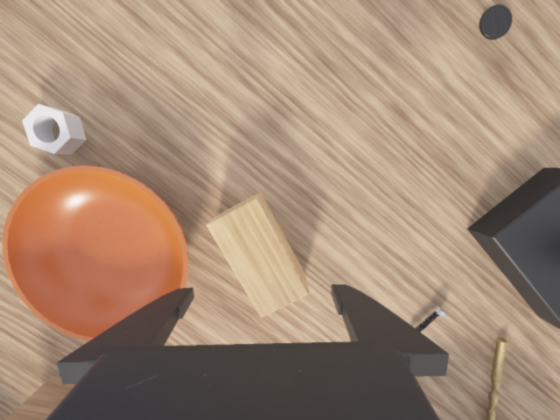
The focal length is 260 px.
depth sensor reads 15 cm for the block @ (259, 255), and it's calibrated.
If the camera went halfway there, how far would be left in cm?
7.5 cm.
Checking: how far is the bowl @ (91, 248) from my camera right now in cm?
~17.7 cm.
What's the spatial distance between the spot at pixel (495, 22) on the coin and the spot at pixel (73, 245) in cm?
~30.1 cm.
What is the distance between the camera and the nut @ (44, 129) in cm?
~16.2 cm.
